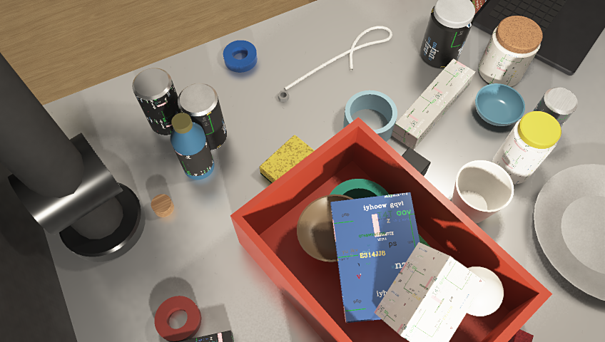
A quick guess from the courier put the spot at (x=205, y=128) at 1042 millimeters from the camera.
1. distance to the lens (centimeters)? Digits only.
88.5
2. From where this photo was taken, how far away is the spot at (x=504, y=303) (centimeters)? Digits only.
81.2
